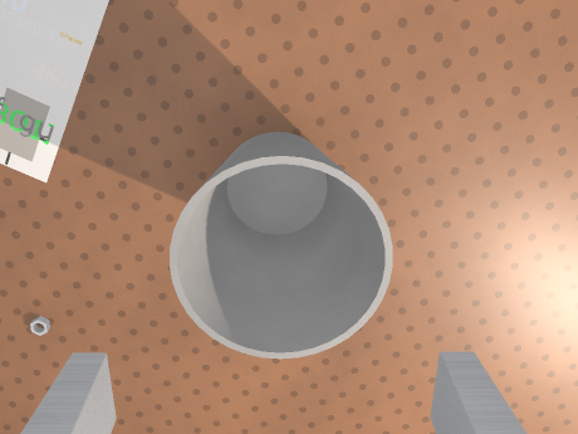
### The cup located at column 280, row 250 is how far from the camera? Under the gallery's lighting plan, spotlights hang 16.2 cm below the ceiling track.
30.4 cm.

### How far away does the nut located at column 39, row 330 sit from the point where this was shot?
33.7 cm.

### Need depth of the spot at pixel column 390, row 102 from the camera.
30 cm.

